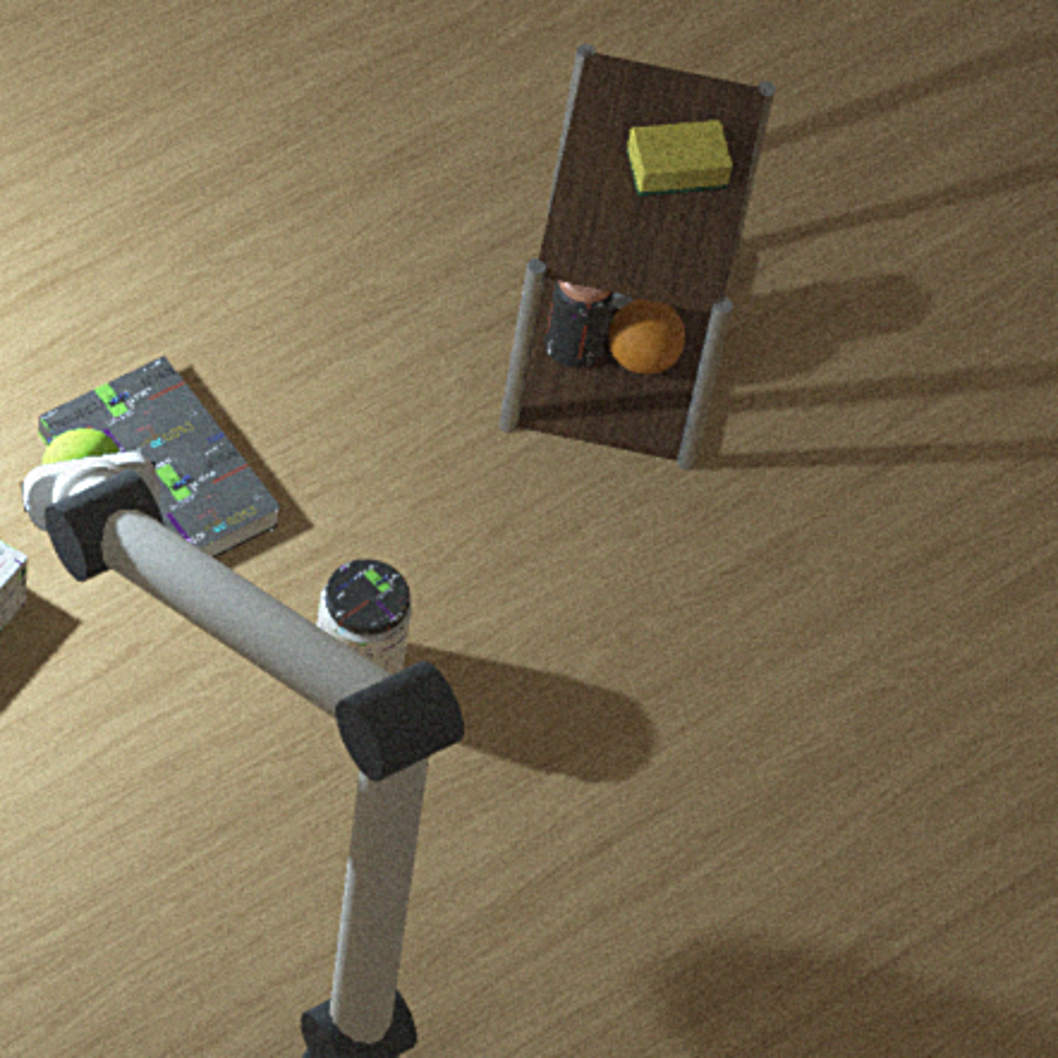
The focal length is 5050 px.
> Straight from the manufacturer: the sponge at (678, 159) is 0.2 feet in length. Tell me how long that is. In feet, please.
0.2 feet.
